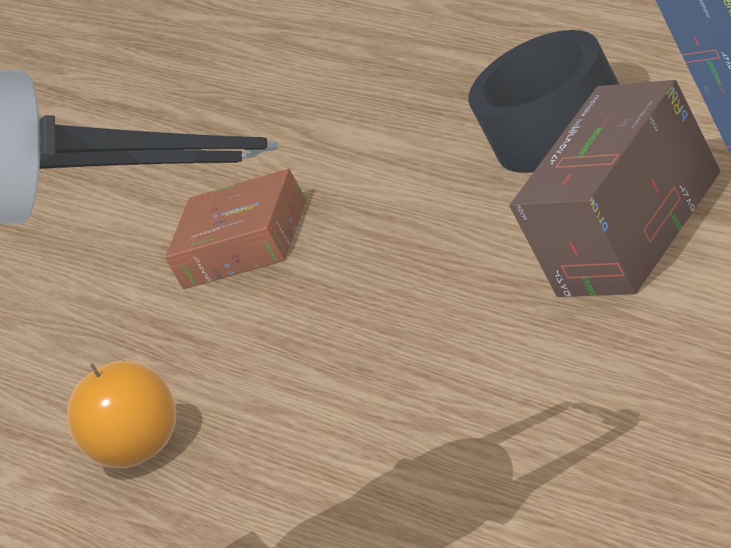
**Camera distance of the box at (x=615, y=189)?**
2.44 m

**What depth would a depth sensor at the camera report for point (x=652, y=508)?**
2.26 m

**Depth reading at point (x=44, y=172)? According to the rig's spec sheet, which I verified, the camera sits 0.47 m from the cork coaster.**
2.98 m

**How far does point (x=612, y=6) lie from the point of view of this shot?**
2.79 m

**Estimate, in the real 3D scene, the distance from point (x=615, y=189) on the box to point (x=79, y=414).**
0.38 m

